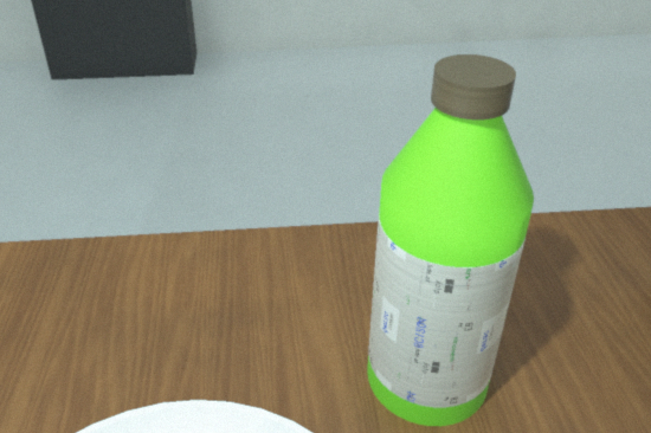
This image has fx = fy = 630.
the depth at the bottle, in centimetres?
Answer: 24.7
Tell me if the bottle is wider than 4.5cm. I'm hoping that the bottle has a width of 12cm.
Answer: yes
